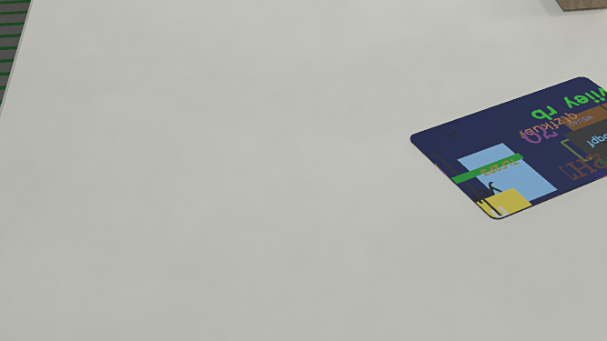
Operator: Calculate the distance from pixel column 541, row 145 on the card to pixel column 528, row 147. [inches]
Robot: 0.2
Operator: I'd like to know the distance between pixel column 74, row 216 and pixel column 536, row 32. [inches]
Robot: 8.4
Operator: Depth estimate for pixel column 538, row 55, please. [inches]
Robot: 15.8
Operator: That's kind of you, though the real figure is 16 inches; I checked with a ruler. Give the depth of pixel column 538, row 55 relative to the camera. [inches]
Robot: 16
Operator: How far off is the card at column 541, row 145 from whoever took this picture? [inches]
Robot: 14
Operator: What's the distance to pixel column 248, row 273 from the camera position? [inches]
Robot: 12.1
